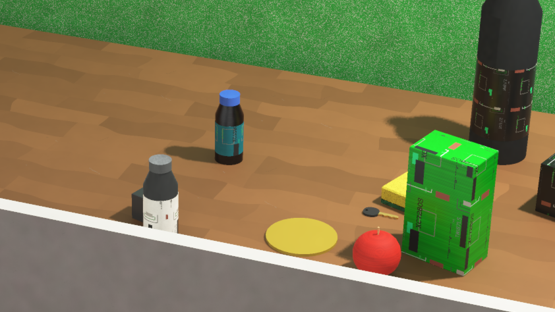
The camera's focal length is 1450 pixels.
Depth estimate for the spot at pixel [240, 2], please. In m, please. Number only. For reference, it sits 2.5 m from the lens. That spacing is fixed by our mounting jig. 2.5
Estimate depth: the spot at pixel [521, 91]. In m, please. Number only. 2.13
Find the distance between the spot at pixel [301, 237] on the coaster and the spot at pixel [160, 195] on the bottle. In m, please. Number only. 0.21
